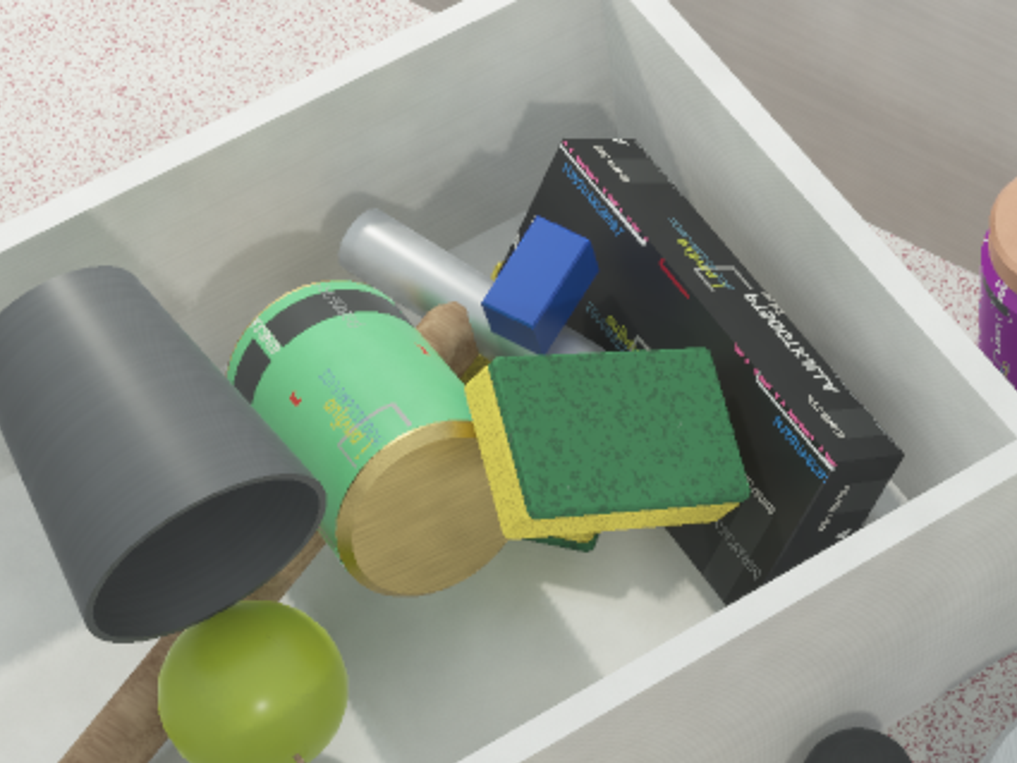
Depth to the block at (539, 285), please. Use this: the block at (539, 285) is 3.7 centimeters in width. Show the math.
Real size = 3.7 cm (your figure)
Edges: (505, 264), (574, 308)
Size in pixels = sqrt((574 - 505)**2 + (308 - 264)**2) = 82 px
Focal length ~ 2890 px
Distance from the camera = focal length * real size / size in pixels = 2890 * 3.7 / 82 = 130.4 cm
